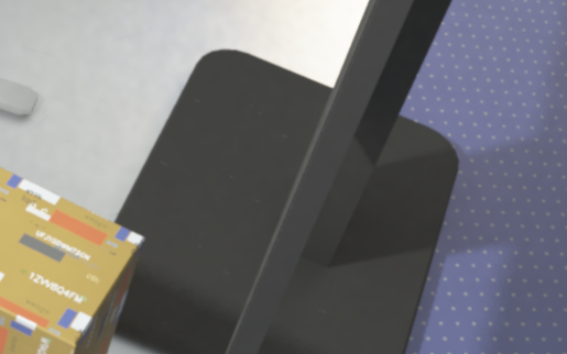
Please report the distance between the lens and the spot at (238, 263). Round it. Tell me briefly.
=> About 0.82 m.
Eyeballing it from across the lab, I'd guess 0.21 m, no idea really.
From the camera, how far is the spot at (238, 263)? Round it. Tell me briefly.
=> It's about 0.82 m away.
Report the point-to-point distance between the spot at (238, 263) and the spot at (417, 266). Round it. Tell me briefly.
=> 0.1 m
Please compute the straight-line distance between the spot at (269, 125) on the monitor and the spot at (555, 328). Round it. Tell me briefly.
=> ~0.2 m
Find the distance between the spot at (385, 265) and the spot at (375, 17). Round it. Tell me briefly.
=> Just about 0.48 m.
